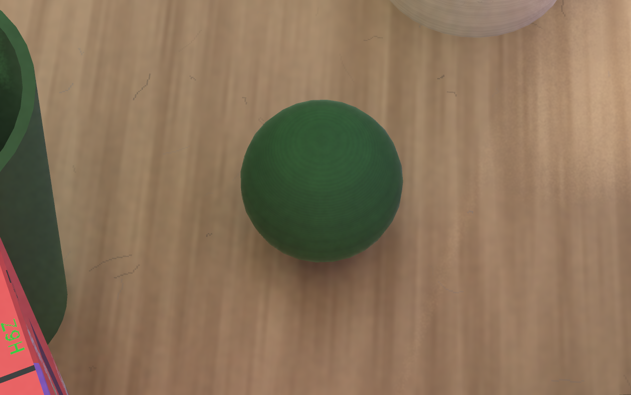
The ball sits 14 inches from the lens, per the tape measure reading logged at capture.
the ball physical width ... 1.7 inches.
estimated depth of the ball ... 14 inches.
